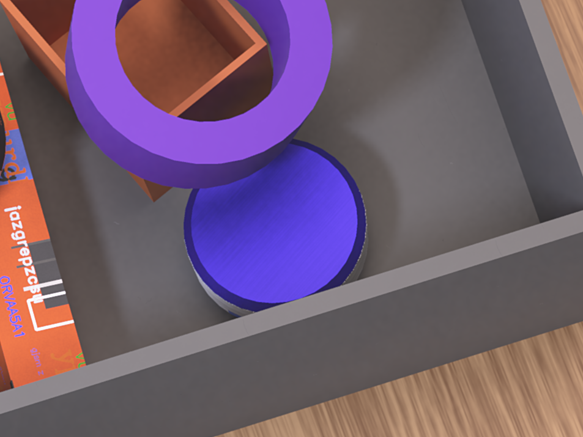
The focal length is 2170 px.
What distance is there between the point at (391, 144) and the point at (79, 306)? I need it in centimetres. approx 16.8 cm
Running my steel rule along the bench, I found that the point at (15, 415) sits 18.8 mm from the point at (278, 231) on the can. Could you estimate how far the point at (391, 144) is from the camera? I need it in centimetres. Somewhere near 104.3 cm.
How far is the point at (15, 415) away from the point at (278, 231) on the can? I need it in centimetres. It looks closer to 18.8 cm, so I'd double-check that 18.8 mm.
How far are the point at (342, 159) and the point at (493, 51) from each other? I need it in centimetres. ~9.4 cm
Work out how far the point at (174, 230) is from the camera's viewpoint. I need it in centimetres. 103.9 cm, roughly.
